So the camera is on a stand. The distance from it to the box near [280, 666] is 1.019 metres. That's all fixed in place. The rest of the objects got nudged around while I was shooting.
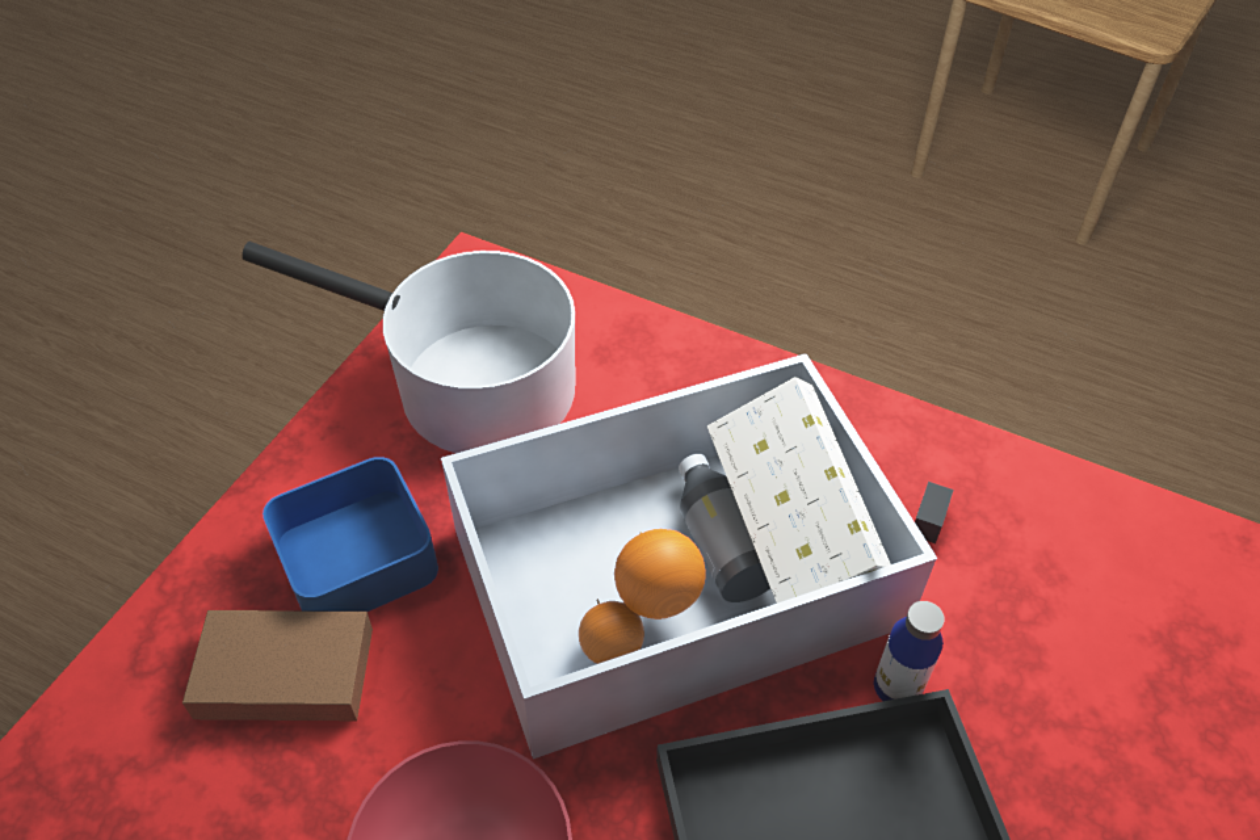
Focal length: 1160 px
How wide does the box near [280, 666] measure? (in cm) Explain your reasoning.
Distance = 101.9 cm (as stated)
Edge pixels: (277, 610), (277, 719)
Span in the image = 719 - 610 = 109 px
Actual span = distance * span in the image / focal length = 101.9 * 109 / 1160 = 9.6 cm
